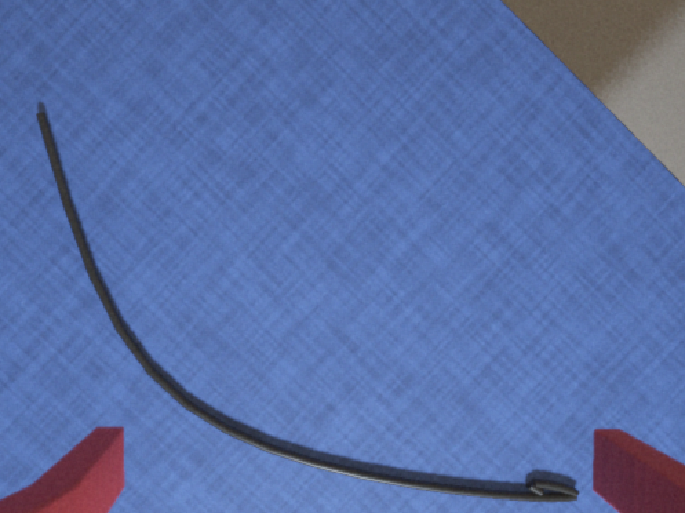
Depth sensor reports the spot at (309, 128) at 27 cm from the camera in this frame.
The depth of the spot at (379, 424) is 28.8 cm.
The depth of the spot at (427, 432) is 29.2 cm.
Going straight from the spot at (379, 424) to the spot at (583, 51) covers 97.2 cm.
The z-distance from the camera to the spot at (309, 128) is 27 cm.
